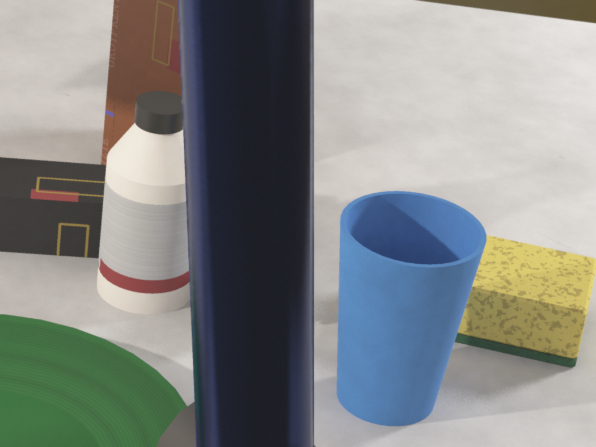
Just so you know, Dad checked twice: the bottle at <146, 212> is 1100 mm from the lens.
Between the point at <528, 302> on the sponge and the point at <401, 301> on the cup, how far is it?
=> 121 mm
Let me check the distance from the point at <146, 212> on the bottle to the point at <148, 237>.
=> 15 mm
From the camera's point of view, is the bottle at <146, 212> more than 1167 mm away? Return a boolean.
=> false
